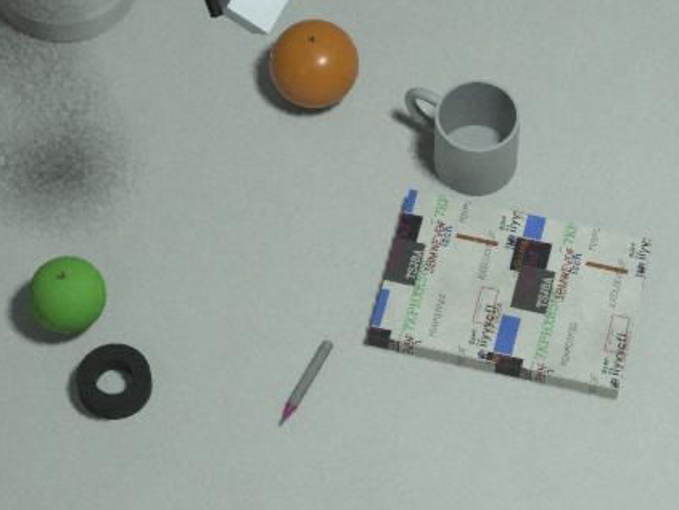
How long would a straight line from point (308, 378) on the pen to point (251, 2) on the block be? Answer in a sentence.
The distance is about 0.39 meters.

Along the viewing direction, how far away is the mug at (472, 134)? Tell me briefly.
Close to 2.58 meters.

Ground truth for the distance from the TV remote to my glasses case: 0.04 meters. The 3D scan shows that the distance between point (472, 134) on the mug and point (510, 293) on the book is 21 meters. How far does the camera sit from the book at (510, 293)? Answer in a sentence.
Its depth is about 2.49 meters.

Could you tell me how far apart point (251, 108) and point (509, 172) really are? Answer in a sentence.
The distance is about 0.24 meters.

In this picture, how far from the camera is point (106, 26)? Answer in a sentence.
That's 2.64 meters.

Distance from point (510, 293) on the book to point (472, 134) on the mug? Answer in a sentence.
That 21 meters doesn't fit this picture. I'd estimate 0.17 meters.

